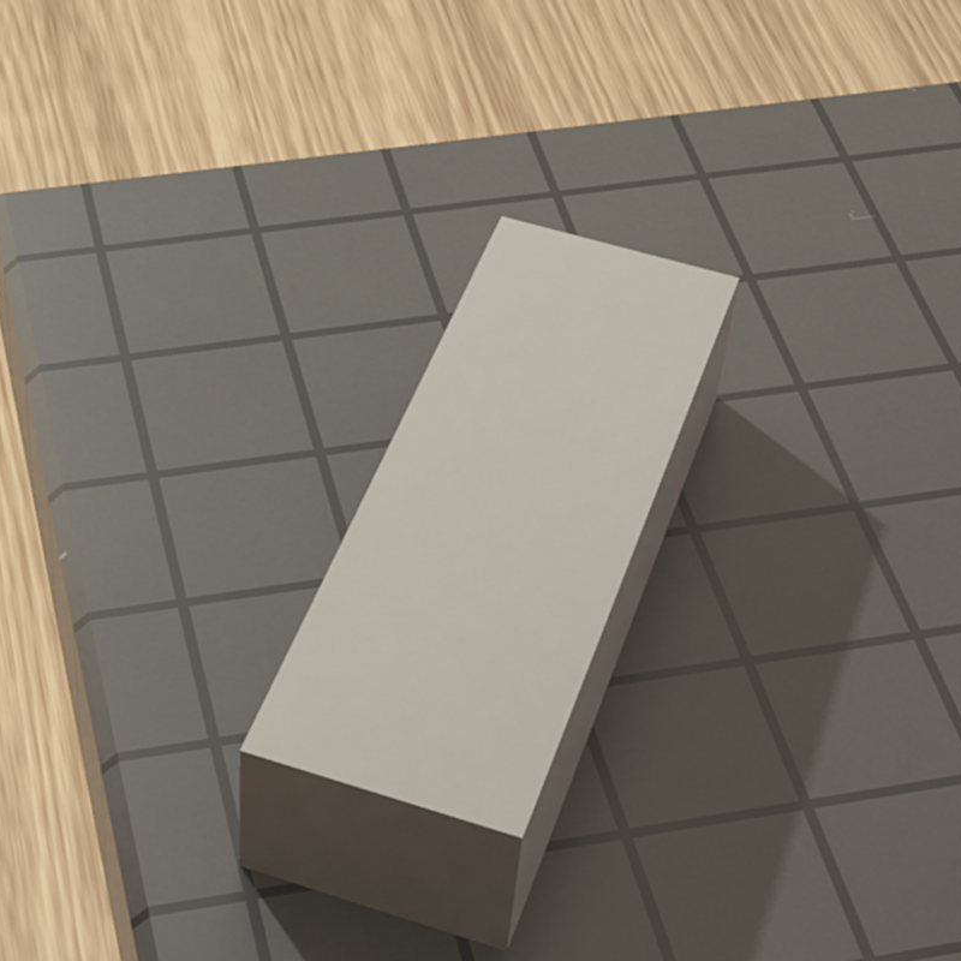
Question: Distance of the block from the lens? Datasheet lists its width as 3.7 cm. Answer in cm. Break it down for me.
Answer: Real size ≈ 3.7 cm (from the question)
Endpoints: (353, 520), (630, 625)
Size in pixels = √((630 - 353)² + (625 - 520)²) = 296 px
Focal length ≈ 2700 px
Distance = focal length × real size / size in pixels = 2700 × 3.7 / 296 = 33.8 cm
